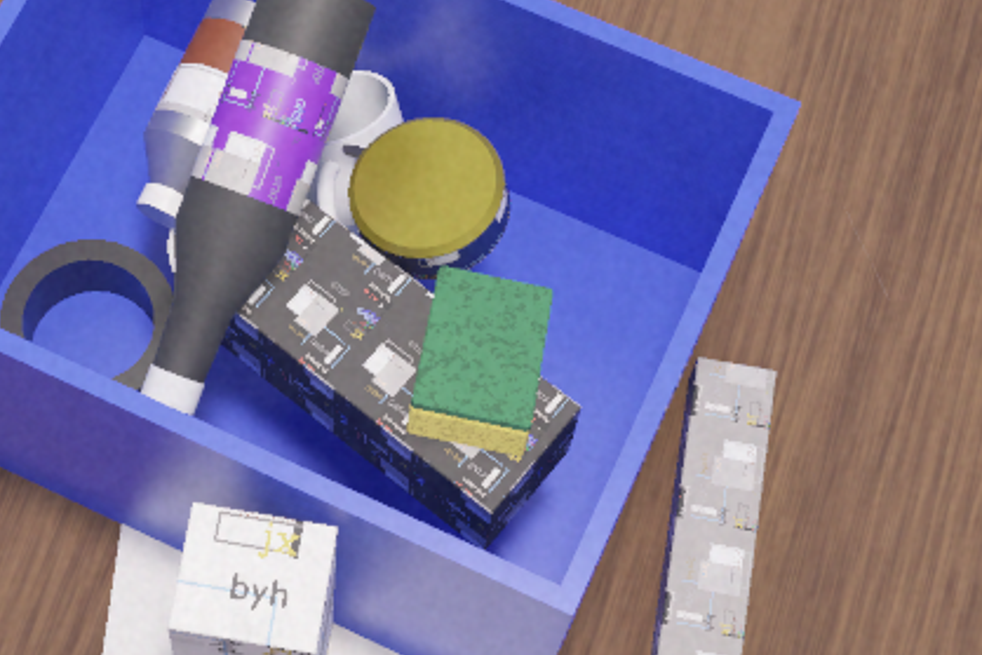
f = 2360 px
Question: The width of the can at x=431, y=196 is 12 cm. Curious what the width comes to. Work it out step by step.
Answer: Physical size ≈ 12.0 cm (your figure)
There's nothing to calculate: the width is 12.0 cm.
